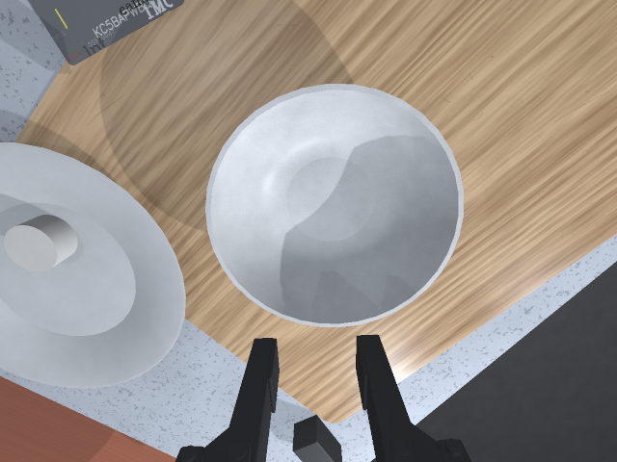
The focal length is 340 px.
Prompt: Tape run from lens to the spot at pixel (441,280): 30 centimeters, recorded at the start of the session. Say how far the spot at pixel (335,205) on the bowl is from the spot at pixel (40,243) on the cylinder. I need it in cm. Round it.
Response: 23

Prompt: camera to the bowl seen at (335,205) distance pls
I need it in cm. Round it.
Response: 27

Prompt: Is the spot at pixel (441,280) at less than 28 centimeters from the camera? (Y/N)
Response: N

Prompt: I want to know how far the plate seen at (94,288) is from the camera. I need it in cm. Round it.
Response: 30

